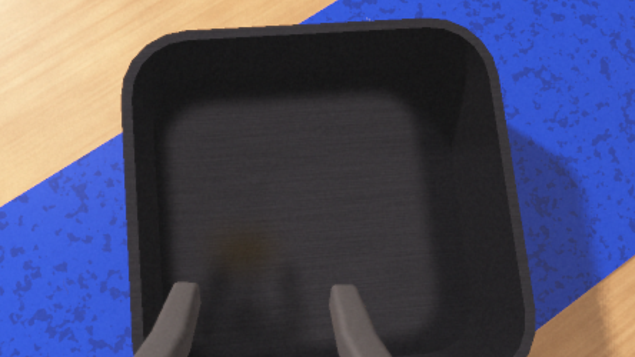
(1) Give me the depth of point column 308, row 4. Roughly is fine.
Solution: about 22 cm
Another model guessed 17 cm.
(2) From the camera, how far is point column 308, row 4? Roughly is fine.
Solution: about 22 cm
